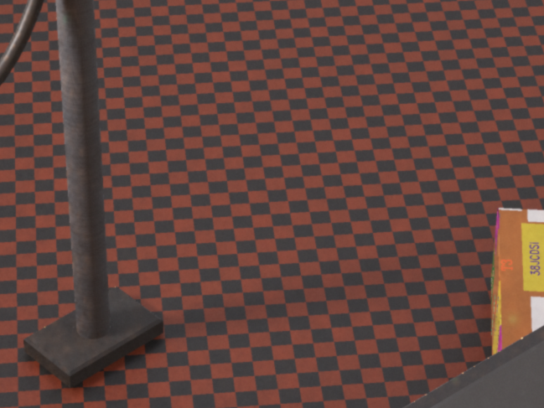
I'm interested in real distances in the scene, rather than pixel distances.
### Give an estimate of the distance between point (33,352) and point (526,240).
approximately 345 millimeters

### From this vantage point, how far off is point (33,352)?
approximately 1459 millimeters

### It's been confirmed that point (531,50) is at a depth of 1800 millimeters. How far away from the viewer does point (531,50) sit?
1800 millimeters

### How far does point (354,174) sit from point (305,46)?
approximately 181 millimeters

